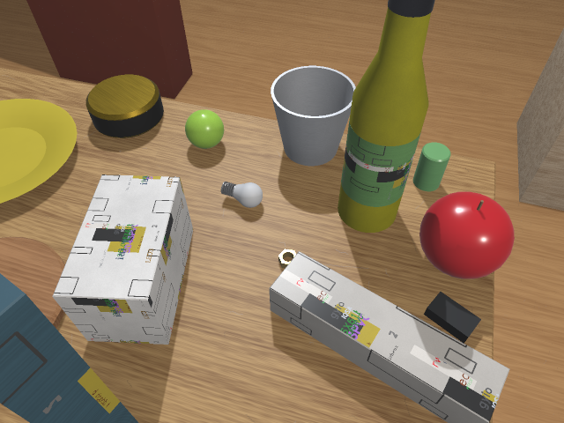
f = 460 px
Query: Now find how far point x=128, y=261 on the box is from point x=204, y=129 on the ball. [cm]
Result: 20.3
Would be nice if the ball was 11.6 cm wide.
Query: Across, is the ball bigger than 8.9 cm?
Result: no
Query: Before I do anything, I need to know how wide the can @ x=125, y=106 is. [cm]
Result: 8.1
